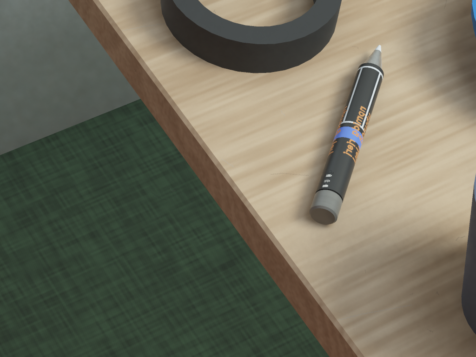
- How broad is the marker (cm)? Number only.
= 1.5
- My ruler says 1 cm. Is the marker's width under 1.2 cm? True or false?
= True
